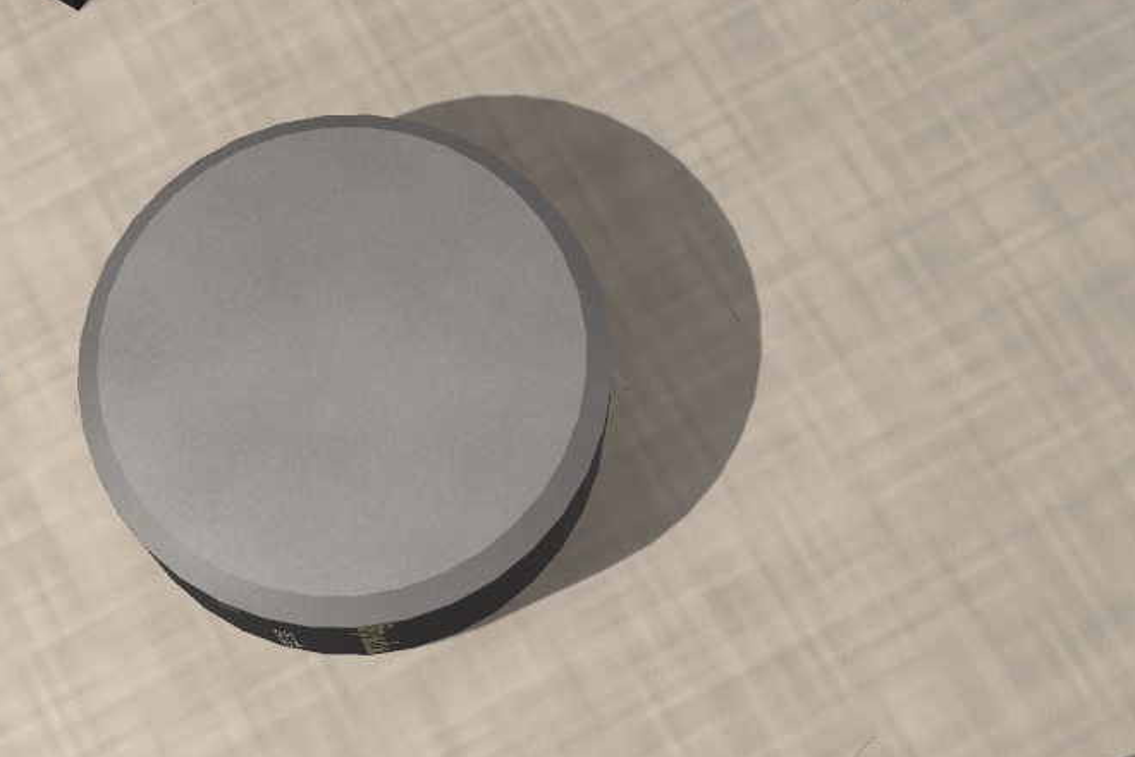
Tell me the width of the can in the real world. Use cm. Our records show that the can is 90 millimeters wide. Edge to edge, the can spans 9 cm.
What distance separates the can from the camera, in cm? The distance from the camera to the can is 34 cm.
